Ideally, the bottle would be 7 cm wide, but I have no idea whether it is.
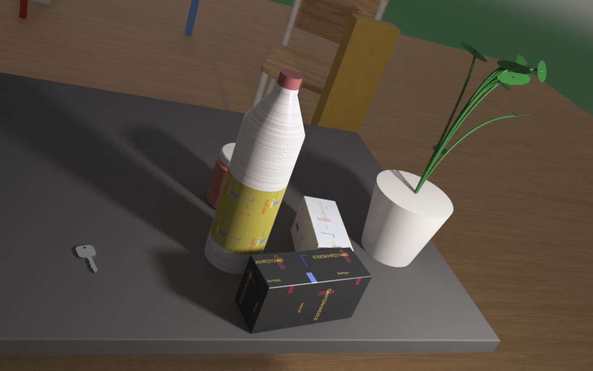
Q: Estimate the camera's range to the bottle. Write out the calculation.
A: Actual size ≈ 8.4 cm
Endpoints: (230, 161), (288, 181)
Size in pixels = √((288 - 230)² + (181 - 161)²) = 61 px
Focal length ≈ 550 px
Distance from the camera = focal length · actual size / size in pixels = 550 · 8.4 / 61 = 75.7 cm
